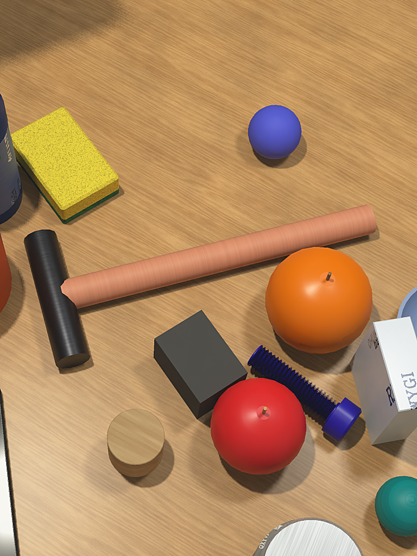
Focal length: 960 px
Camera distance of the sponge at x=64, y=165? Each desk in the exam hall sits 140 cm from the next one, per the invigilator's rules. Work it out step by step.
Physical size ≈ 8.9 cm
Opposite edges: (33, 122), (95, 206)
Size in the image = √((95 - 33)² + (206 - 122)²) = 104 px
Distance = focal length × physical size / size in the image = 960 × 8.9 / 104 = 82.2 cm
